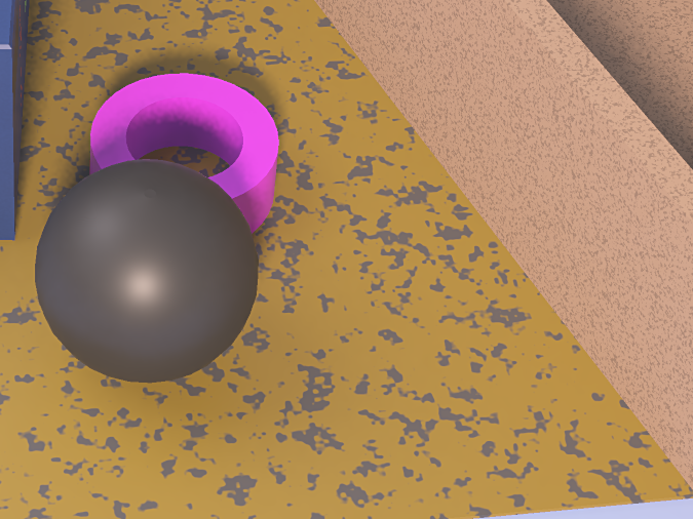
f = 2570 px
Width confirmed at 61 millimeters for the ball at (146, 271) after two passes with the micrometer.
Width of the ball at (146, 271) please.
61 millimeters
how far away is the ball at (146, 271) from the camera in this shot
about 685 millimeters
